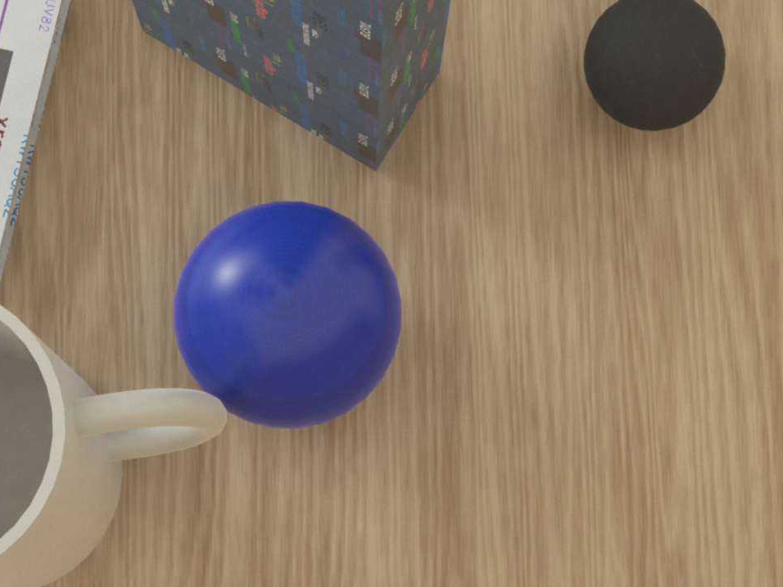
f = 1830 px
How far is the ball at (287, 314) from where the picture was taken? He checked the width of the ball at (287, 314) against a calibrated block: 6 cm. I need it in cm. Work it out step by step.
True size = 6.0 cm (your figure)
Edge pixels: (174, 315), (400, 315)
Apparent size = 400 - 174 = 226 px
Depth = focal length * true size / apparent size = 1830 * 6.0 / 226 = 48.6 cm
